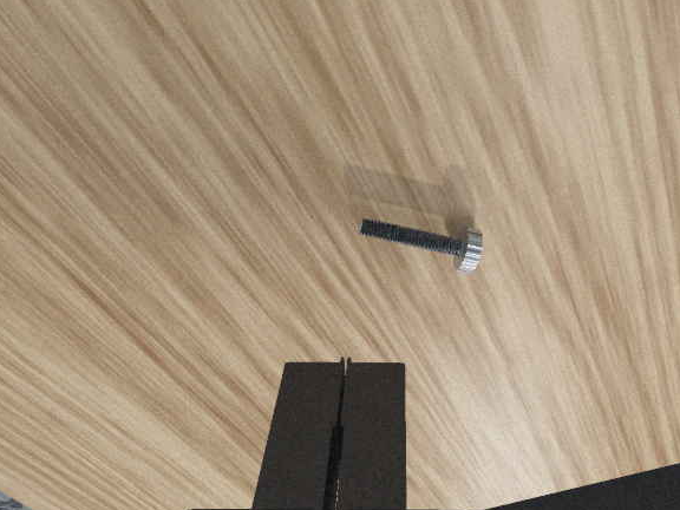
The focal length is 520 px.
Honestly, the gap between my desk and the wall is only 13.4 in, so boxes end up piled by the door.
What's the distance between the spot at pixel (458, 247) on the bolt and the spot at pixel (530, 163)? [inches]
1.3
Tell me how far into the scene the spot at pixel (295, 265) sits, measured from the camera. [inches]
7.1
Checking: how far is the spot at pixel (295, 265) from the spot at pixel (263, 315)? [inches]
1.1
